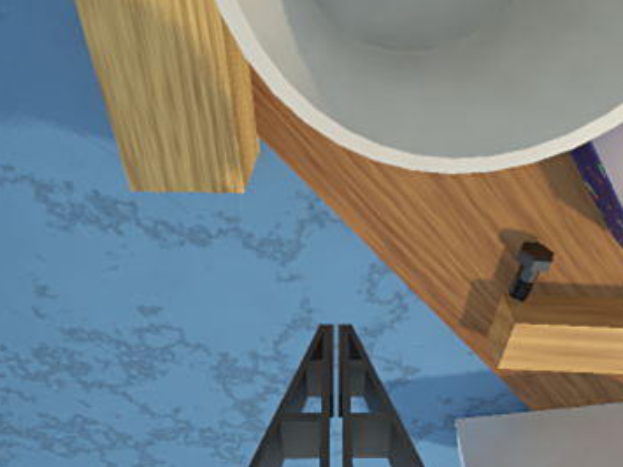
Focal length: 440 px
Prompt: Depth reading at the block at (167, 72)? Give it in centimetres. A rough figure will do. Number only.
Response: 12

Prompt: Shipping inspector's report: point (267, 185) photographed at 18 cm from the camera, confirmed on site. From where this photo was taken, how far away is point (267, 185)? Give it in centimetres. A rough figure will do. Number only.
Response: 18

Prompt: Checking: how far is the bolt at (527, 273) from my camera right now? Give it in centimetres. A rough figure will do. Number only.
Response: 18

